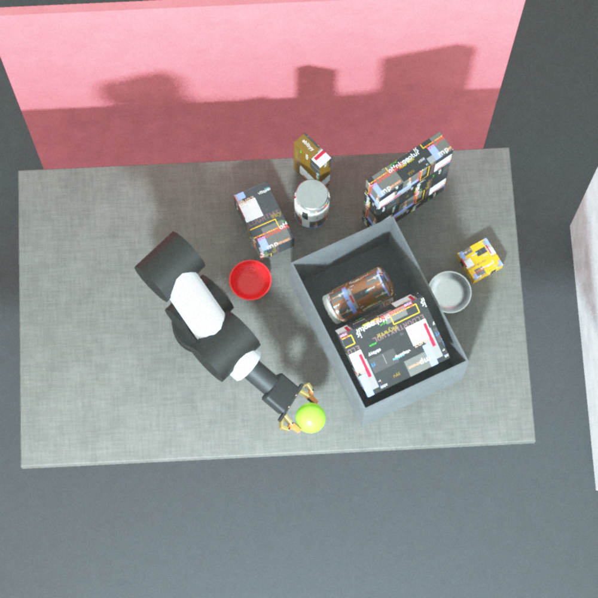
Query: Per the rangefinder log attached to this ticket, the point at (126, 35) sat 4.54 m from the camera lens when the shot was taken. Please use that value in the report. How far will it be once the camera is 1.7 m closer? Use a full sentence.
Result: That comes to 2.84 m.
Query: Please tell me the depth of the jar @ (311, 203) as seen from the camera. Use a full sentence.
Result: Relative to the camera, the jar @ (311, 203) sits at a depth of 4.59 m.
